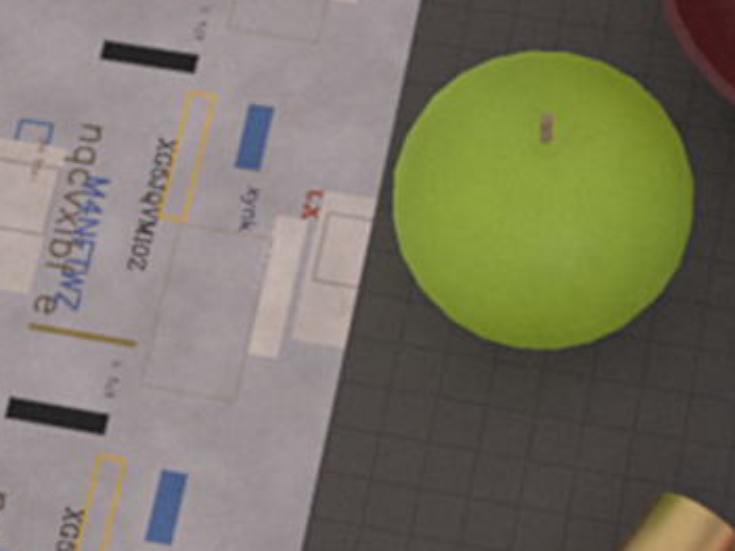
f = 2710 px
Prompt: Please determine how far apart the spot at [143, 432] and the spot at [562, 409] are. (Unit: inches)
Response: From the spot at [143, 432] to the spot at [562, 409] it is 39.8 inches.

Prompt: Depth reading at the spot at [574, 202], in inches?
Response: Seen from the camera, the spot at [574, 202] lies at a depth of 23.7 inches.

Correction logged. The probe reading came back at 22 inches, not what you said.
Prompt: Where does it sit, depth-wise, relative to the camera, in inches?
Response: In camera coordinates, the spot at [574, 202] has a depth of 22 inches.

